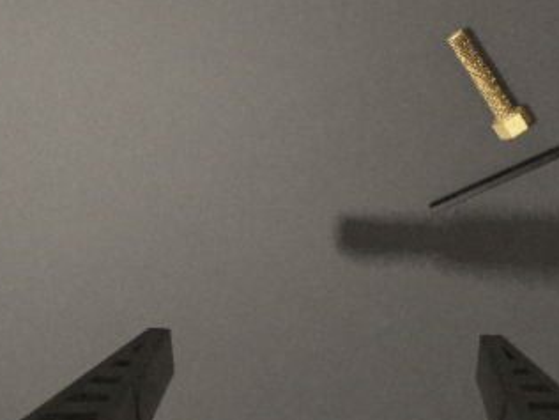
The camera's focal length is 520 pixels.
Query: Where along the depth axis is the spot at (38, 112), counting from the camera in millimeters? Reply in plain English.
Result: About 234 mm.
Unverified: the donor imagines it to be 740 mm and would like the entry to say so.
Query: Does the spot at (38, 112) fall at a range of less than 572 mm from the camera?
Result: yes
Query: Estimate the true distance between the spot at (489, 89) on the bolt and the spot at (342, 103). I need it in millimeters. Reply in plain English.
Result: My estimate is 60 mm.
